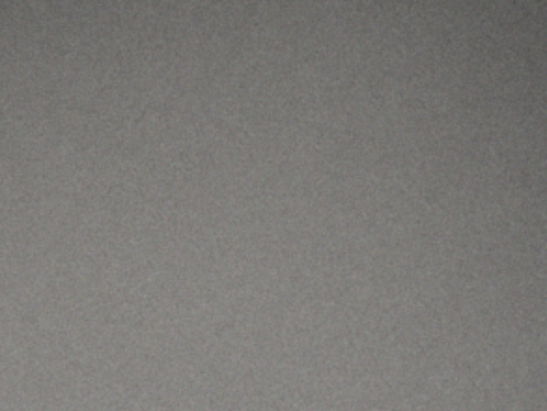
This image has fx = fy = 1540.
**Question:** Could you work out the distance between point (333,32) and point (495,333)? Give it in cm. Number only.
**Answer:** 5.7

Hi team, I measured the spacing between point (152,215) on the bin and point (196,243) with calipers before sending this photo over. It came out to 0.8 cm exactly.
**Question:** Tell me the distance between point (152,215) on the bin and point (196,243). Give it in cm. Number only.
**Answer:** 0.8

